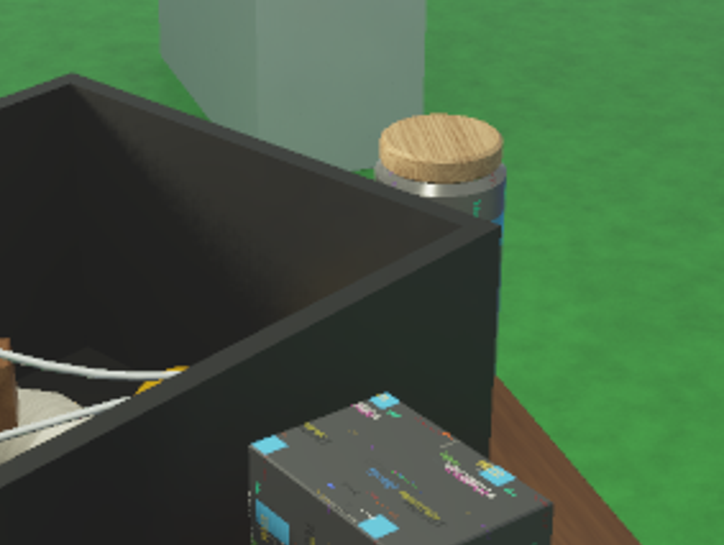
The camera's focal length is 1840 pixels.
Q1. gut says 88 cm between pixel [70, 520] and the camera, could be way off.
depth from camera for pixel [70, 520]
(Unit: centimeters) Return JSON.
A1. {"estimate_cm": 68.9}

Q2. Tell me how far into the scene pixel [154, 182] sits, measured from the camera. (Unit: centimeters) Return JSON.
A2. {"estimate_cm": 99.3}

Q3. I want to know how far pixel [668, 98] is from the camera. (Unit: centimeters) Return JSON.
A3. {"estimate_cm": 401.7}

